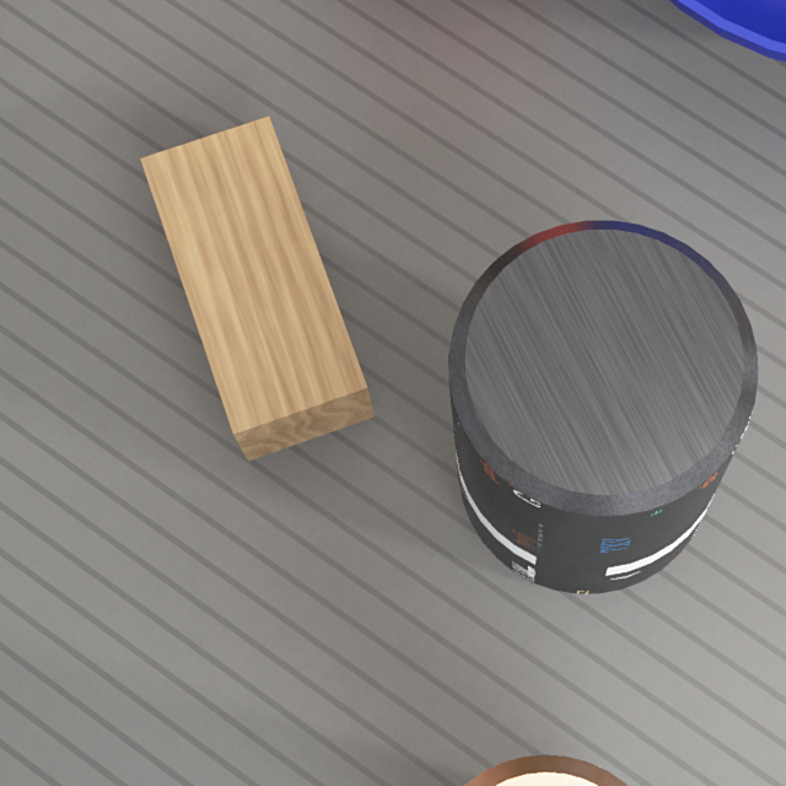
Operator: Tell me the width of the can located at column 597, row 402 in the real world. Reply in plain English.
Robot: 2.8 in or so.
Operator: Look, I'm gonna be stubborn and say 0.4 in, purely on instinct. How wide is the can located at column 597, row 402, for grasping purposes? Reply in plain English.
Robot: I'd put it at 2.8 in.
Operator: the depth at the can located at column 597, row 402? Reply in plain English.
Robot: 16.5 in.
